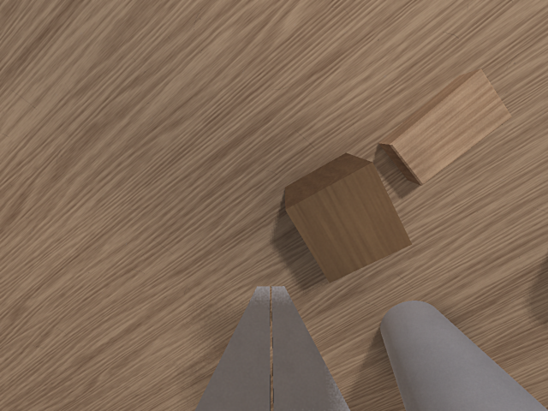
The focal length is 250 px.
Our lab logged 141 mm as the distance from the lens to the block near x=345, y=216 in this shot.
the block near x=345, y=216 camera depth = 141 mm
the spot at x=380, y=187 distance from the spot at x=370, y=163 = 15 mm
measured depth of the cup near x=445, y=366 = 157 mm
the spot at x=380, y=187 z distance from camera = 135 mm
